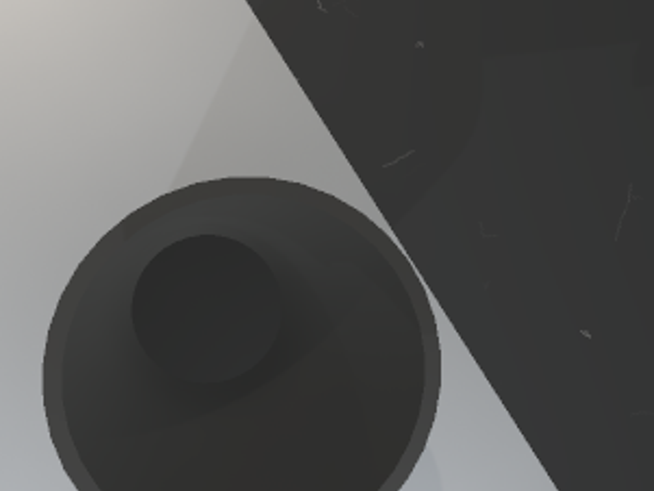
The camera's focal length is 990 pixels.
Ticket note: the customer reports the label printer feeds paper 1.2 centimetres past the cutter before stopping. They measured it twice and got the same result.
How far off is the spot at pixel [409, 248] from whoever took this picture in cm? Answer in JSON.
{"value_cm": 28.9}
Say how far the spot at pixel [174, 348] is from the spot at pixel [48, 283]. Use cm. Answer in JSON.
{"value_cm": 3.8}
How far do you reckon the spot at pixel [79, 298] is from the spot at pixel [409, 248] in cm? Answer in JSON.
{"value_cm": 14.2}
